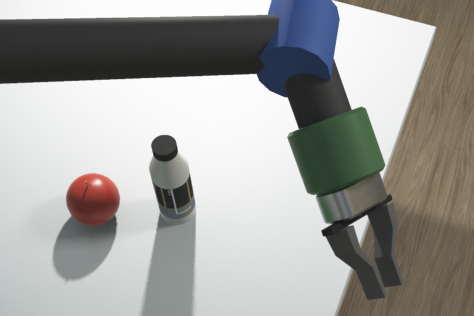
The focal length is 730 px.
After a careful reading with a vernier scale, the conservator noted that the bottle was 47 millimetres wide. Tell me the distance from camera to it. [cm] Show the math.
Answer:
True size ≈ 4.7 cm, as given
Opposite edges: (152, 183), (190, 175)
Size in the image = √((190 - 152)² + (183 - 175)²) = 39 px
Depth = focal length × true size / size in the image = 730 × 4.7 / 39 = 88.0 cm
